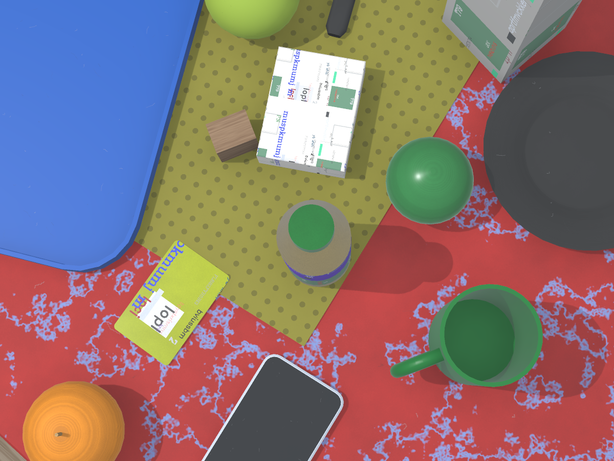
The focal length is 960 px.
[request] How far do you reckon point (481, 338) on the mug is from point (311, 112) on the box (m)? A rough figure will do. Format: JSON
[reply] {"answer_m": 0.22}
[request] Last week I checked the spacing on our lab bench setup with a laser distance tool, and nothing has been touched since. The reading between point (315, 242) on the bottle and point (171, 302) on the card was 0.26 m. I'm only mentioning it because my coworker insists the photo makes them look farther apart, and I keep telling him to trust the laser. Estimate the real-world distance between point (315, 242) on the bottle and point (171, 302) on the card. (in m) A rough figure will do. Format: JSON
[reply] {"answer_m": 0.26}
